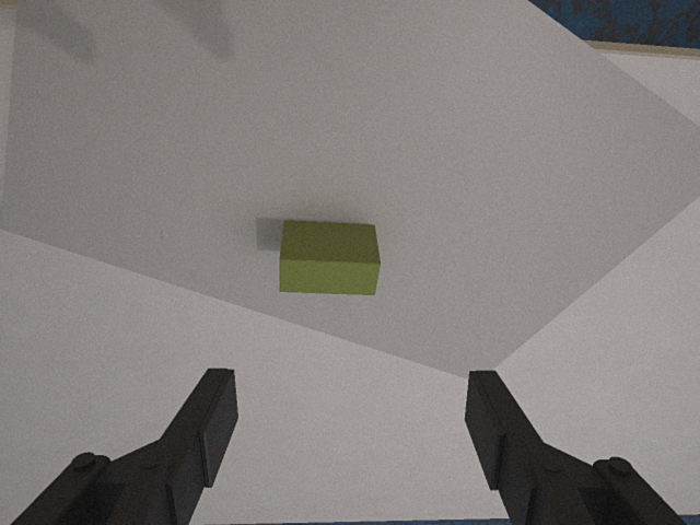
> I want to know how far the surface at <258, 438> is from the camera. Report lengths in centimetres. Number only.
64.9
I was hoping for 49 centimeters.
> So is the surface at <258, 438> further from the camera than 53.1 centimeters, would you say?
Yes
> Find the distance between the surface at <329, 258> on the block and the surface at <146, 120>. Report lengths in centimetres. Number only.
17.5
